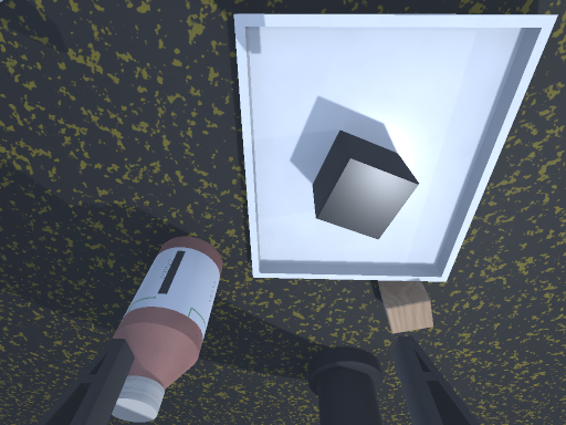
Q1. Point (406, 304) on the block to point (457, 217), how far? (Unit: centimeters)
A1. 8.4 cm

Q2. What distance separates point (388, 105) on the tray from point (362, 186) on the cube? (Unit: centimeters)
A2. 6.2 cm

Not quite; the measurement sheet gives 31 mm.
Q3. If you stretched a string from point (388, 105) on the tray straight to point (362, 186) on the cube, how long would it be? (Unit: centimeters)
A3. 3.1 cm

